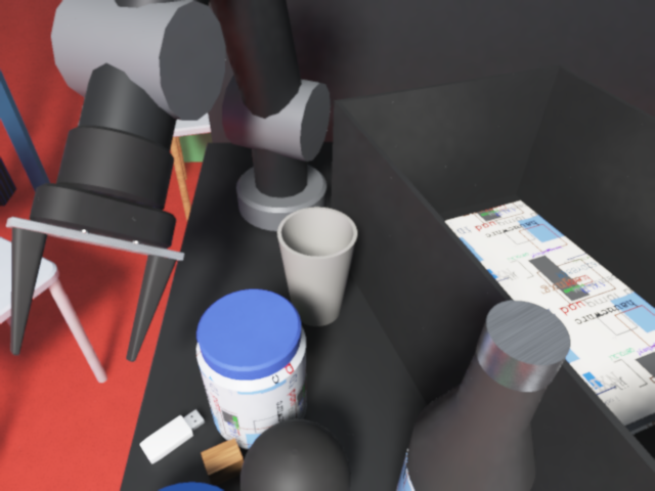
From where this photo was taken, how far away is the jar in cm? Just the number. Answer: 31.2
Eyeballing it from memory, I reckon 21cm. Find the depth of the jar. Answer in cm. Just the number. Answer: 31.2
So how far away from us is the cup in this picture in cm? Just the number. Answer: 41.2
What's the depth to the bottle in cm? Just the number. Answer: 19.4
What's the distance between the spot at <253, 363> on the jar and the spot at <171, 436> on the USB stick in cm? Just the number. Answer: 12.3
